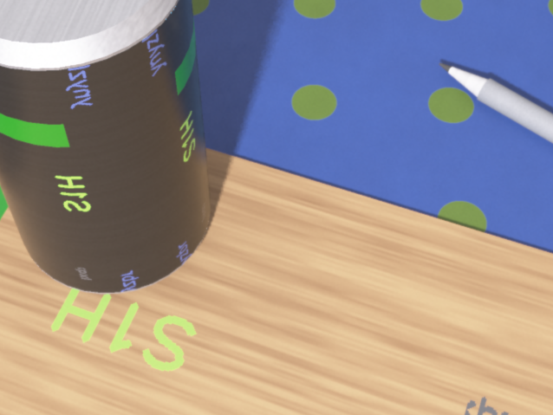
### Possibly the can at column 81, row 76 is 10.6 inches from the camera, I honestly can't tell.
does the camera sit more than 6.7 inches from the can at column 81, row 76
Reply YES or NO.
YES

